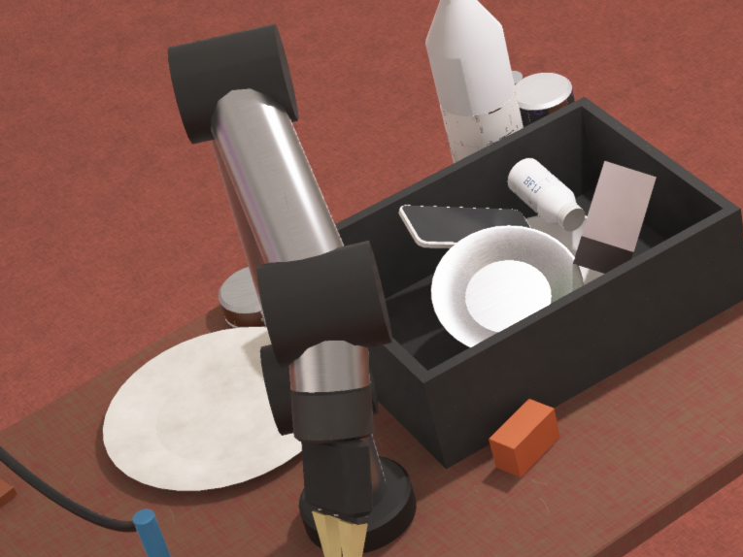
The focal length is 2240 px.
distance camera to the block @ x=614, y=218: 2.37 m
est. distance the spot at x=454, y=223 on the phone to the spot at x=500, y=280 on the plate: 0.1 m
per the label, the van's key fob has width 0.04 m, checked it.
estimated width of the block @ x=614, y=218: 0.06 m
